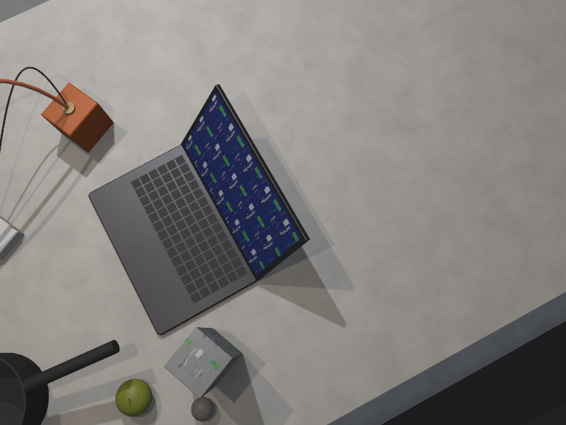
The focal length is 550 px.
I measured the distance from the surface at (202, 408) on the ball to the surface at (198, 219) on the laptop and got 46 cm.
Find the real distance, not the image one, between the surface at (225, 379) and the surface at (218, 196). roughly 45 cm
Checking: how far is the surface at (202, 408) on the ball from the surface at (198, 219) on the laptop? 46 cm
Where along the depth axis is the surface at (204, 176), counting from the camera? roughly 141 cm
